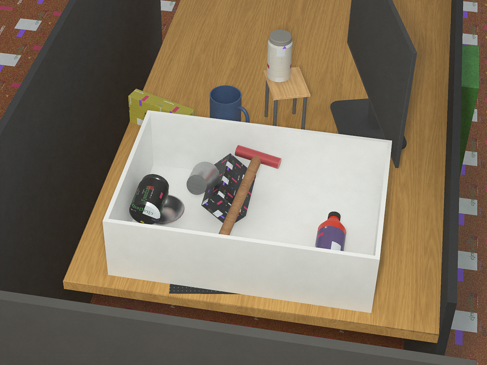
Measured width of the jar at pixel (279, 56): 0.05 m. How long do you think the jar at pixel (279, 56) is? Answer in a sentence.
The span of the jar at pixel (279, 56) along its longest direction is 0.11 m.
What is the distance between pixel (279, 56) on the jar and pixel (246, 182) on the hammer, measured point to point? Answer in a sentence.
The straight-line distance between pixel (279, 56) on the jar and pixel (246, 182) on the hammer is 0.31 m.
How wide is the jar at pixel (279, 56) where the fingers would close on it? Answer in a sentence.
Measured across, the jar at pixel (279, 56) comes to 0.05 m.
